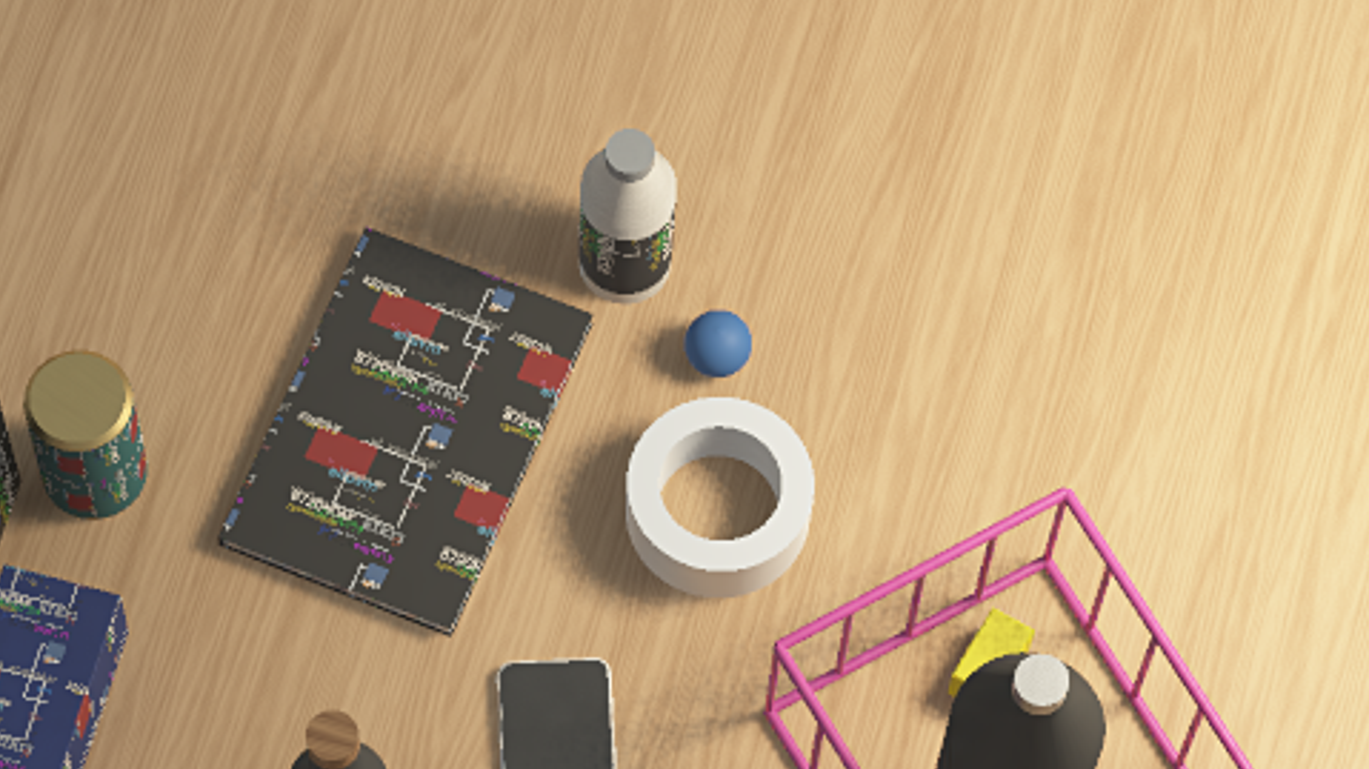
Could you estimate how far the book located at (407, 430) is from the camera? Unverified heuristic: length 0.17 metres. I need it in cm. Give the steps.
Real size ≈ 23.2 cm
Edges: (333, 590), (478, 270)
Apparent size = √((478 − 333)² + (590 − 270)²) = 351 px
Focal length ≈ 4680 px
Depth = focal length × real size / apparent size = 4680 × 23.2 / 351 = 309.3 cm
